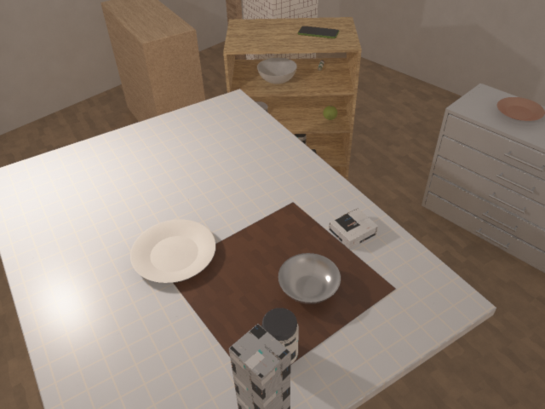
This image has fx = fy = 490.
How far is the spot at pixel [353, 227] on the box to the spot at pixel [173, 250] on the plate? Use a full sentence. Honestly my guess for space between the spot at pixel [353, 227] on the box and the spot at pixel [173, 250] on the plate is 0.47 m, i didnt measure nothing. The Euclidean distance from the spot at pixel [353, 227] on the box to the spot at pixel [173, 250] on the plate measures 0.423 m.
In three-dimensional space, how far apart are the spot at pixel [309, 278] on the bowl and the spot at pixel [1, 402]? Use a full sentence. In the real scene, the spot at pixel [309, 278] on the bowl and the spot at pixel [1, 402] are separated by 1.44 m, point to point.
